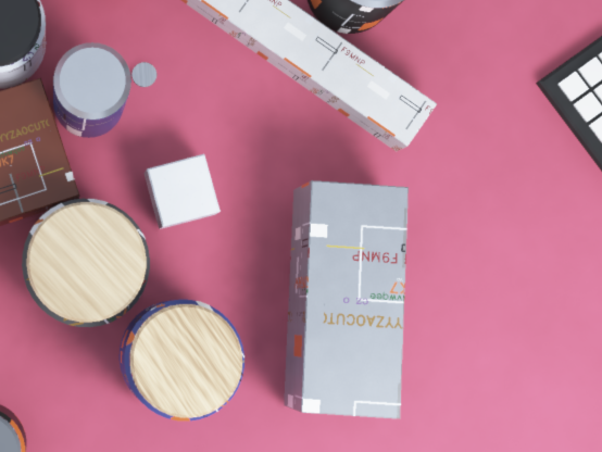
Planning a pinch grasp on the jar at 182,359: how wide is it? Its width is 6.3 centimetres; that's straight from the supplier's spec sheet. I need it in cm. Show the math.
Actual size ≈ 6.3 cm (as stated)
Answer: 6.3 cm
